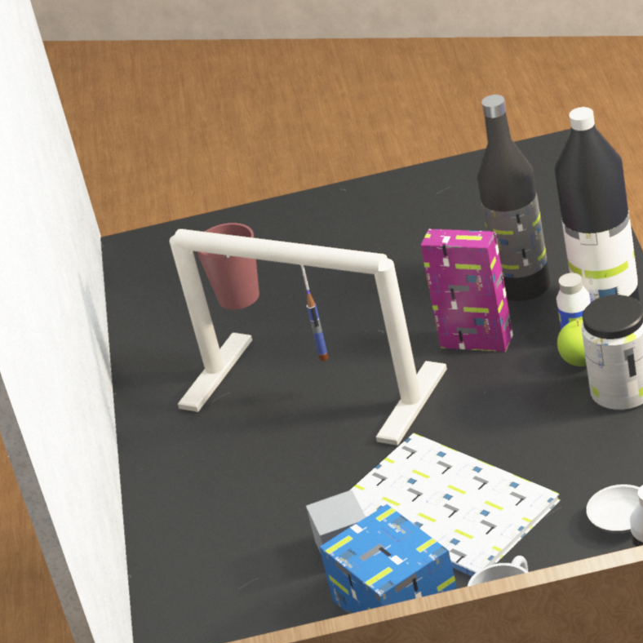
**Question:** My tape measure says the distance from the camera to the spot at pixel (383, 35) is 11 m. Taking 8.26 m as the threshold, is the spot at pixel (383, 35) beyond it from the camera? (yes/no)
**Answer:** Yes.

